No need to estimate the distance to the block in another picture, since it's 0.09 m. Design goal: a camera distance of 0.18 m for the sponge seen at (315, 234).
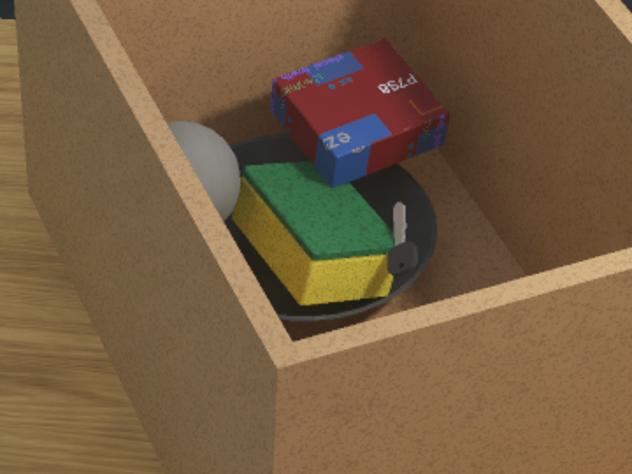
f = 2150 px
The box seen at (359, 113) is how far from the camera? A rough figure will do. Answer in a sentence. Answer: The depth of the box seen at (359, 113) is 1.23 m.
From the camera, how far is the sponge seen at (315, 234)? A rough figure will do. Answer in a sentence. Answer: The depth of the sponge seen at (315, 234) is 1.18 m.
